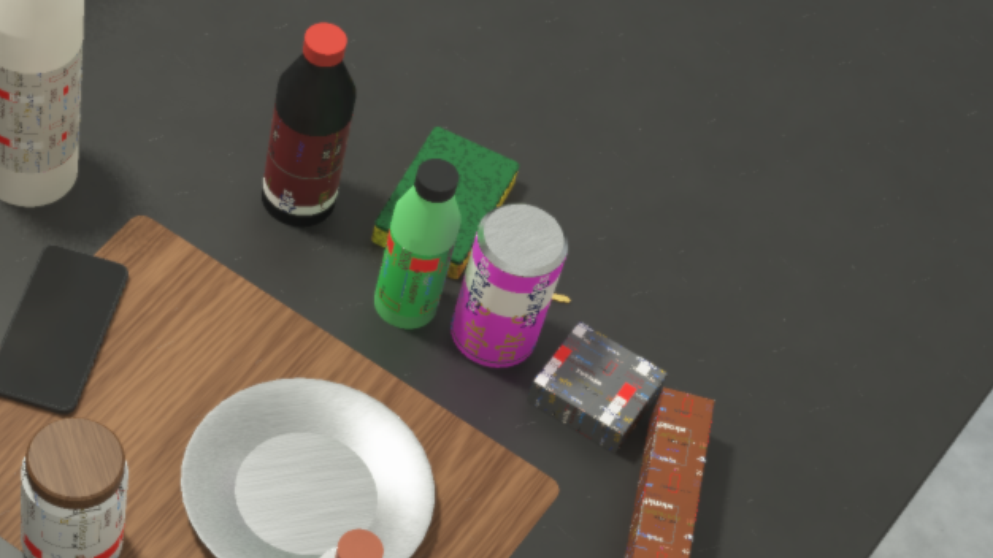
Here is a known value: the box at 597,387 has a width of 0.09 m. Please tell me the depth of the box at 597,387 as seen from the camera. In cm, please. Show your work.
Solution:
Physical span ~ 9.0 cm (from the question)
Edge pixels: (551, 358), (643, 414)
Span in pixels = sqrt((643 - 551)**2 + (414 - 358)**2) = 108 px
Focal length ~ 2220 px
Depth = focal length * physical span / span in pixels = 2220 * 9.0 / 108 = 185.0 cm
